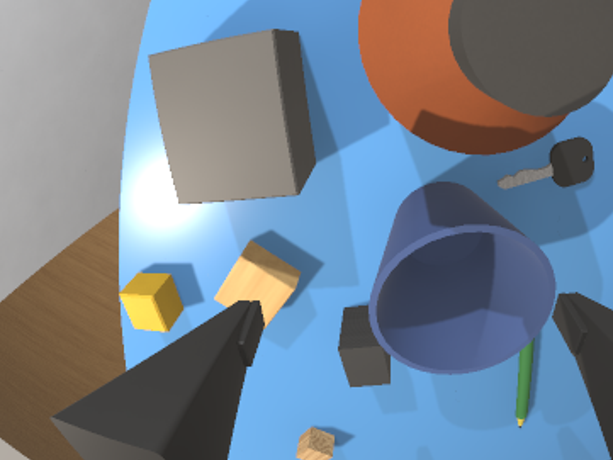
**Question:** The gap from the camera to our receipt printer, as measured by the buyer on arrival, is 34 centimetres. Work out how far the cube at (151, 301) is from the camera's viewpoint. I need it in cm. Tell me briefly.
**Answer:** Depth: 24.3 centimetres.

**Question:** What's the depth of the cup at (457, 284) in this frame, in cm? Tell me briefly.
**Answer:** About 20.6 centimetres from the camera.

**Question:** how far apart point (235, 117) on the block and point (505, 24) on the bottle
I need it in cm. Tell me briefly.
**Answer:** I'd say 12.7 centimetres.

